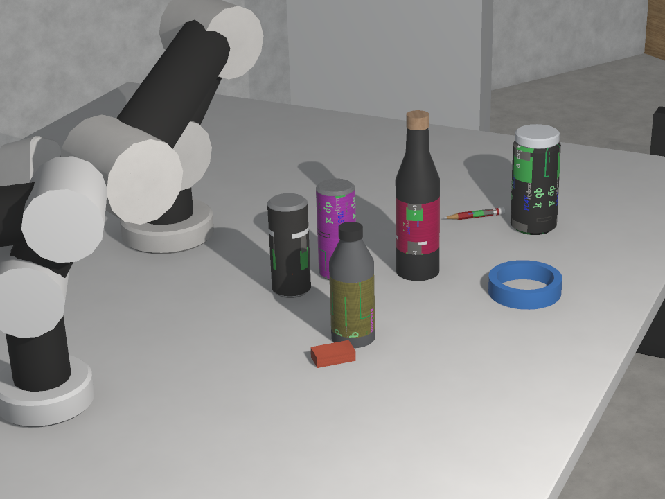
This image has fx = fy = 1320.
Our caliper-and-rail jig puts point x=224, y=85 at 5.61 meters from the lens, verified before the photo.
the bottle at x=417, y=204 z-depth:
2.14 meters
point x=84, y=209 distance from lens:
1.72 meters
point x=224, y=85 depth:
5.61 meters
